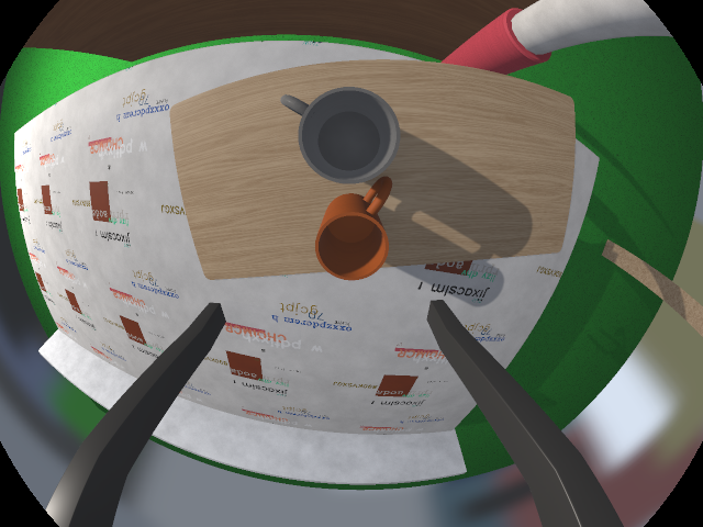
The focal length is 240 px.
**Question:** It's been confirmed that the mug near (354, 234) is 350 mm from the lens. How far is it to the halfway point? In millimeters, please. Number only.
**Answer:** 175

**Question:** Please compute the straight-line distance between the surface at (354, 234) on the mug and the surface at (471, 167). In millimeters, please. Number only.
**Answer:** 202

